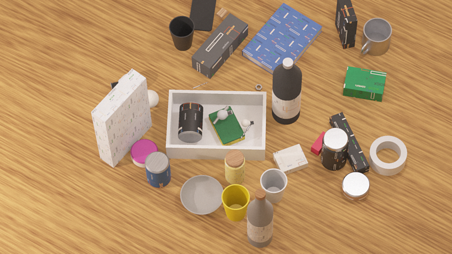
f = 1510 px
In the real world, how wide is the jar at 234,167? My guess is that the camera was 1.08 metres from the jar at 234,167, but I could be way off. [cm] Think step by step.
Depth ~ 449.8 cm
Edge pixels: (225, 167), (244, 167)
Size in the image = 244 - 225 = 19 px
Actual size = depth * size in the image / focal length = 449.8 * 19 / 1510 = 5.7 cm
